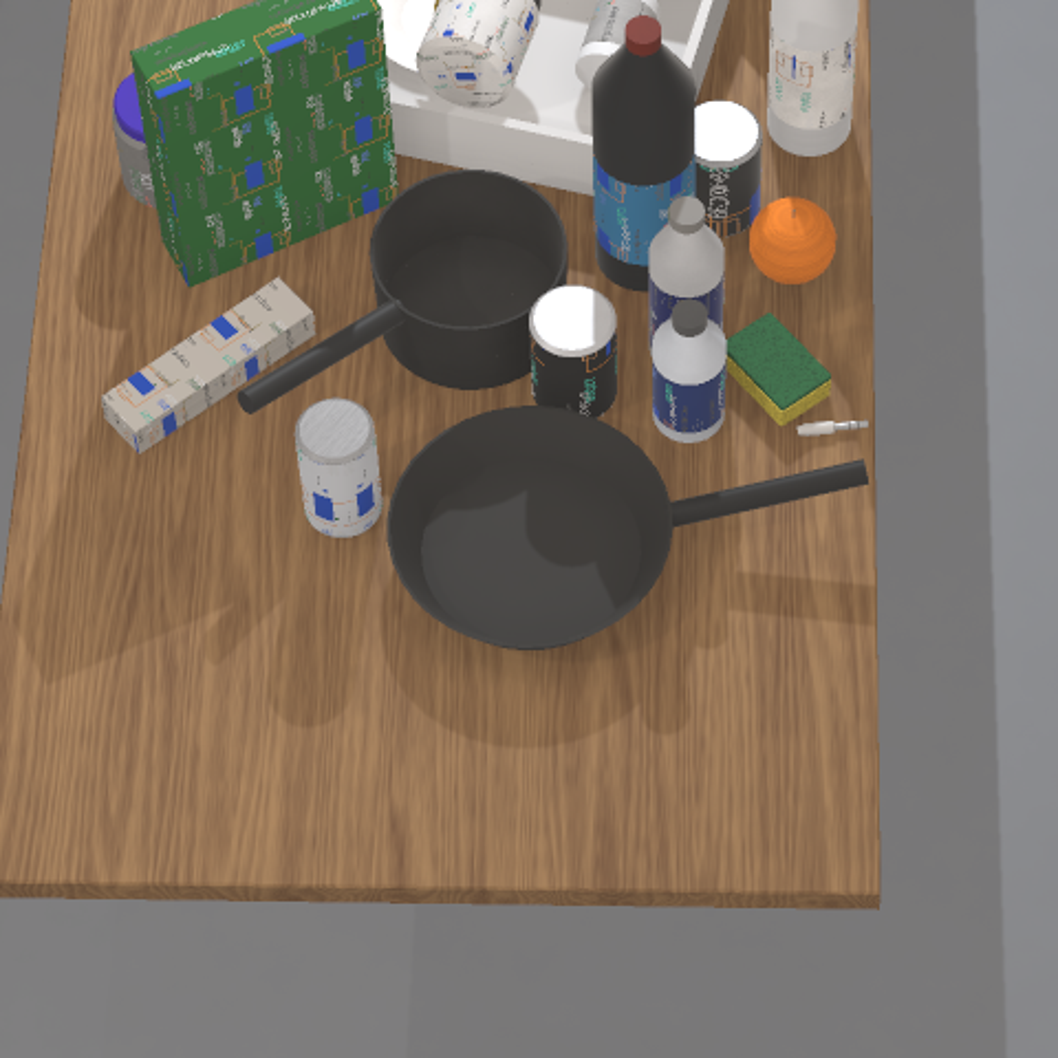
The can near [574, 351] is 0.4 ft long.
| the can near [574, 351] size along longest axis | 0.4 ft. |
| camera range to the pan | 13.1 ft. |
